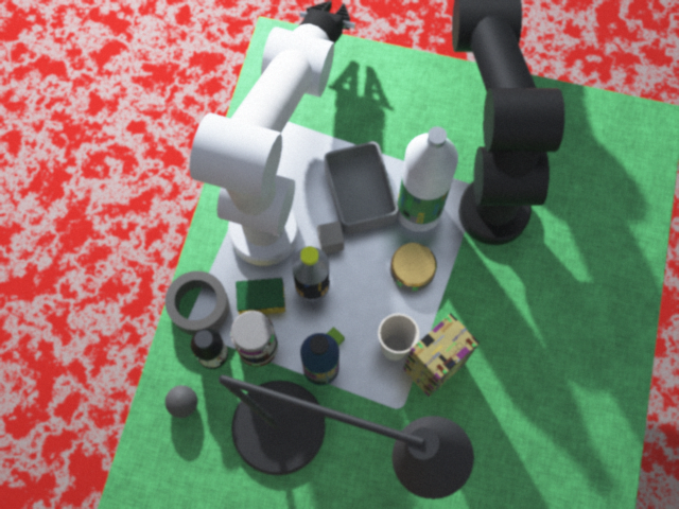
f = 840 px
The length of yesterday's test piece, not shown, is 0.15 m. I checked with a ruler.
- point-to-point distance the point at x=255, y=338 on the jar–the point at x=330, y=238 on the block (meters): 0.26
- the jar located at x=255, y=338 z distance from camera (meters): 1.4
